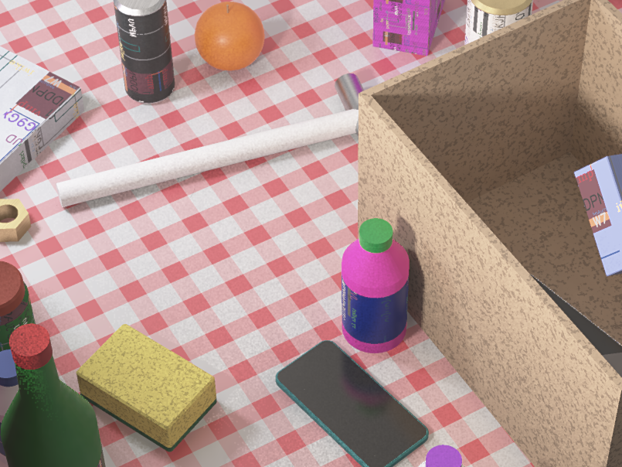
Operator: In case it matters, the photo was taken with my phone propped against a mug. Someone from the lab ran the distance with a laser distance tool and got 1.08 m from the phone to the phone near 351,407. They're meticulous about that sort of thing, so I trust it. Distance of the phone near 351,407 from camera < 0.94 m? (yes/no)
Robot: no
